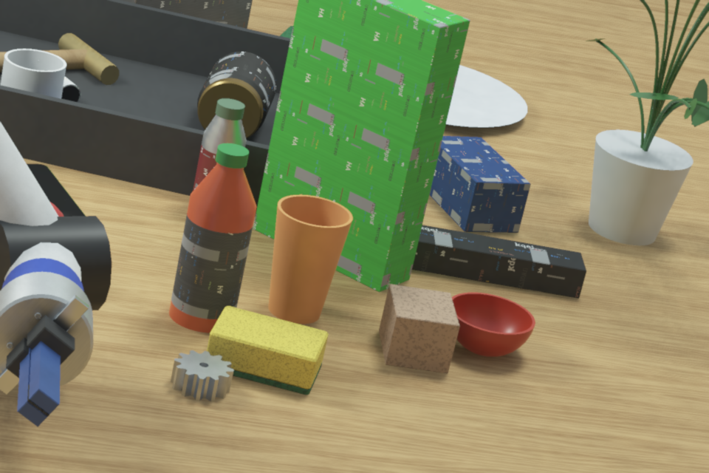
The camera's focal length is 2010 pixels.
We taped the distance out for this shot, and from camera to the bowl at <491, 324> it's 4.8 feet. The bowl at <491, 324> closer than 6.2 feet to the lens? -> yes
